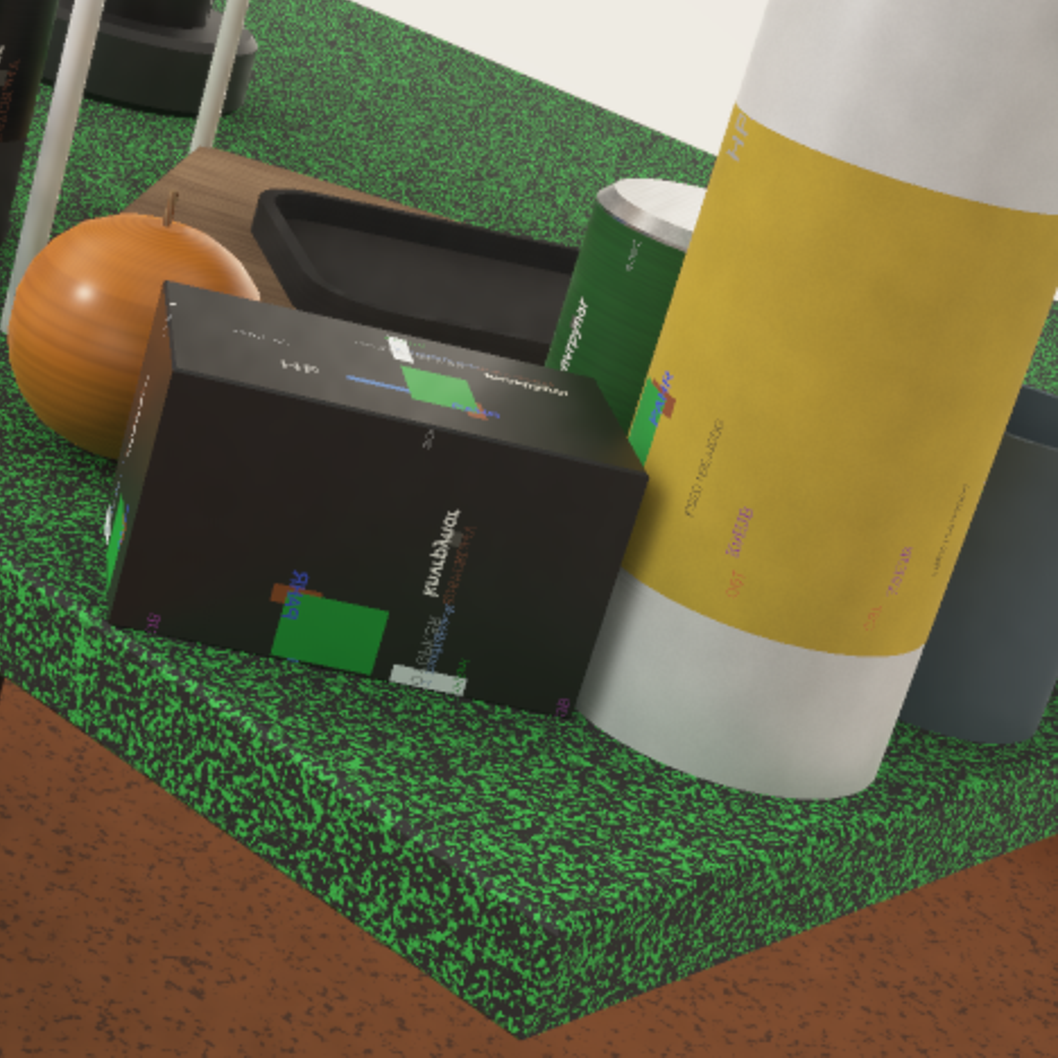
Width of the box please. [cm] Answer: 13 cm
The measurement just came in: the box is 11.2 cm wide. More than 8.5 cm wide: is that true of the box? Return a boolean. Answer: true
